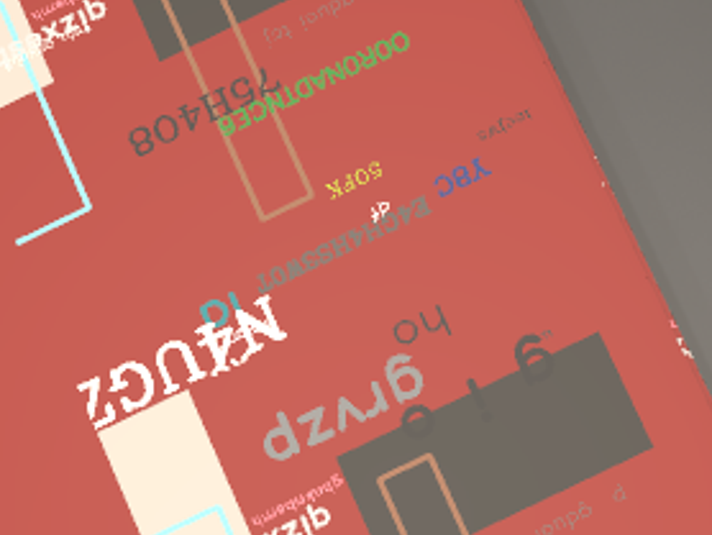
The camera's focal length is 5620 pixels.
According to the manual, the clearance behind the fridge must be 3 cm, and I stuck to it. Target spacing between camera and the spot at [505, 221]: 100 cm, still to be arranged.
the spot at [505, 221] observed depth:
99 cm
